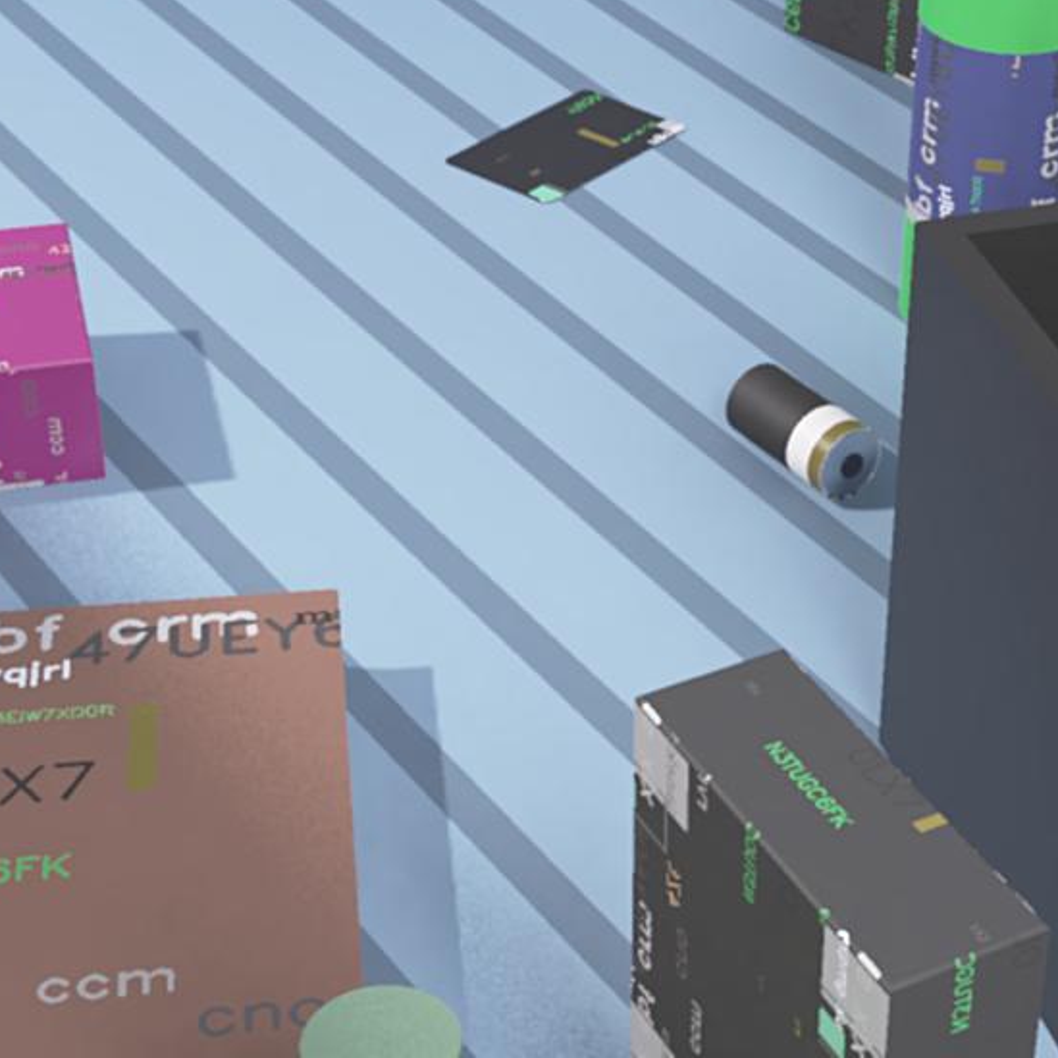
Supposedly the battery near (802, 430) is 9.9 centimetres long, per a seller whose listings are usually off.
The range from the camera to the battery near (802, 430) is 91.6 centimetres.
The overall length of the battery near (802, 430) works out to 5.6 centimetres.
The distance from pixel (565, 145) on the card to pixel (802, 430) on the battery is 25.5 centimetres.
